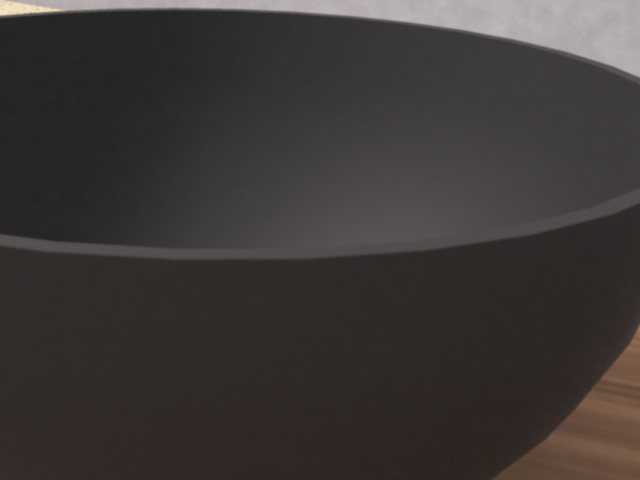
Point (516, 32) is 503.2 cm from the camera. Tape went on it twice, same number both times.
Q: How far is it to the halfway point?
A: 251.6 cm.
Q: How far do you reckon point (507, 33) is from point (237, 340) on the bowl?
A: ~502.3 cm.
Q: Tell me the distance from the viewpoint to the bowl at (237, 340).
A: ~17.2 cm.
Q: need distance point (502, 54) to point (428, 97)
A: ~2.8 cm.
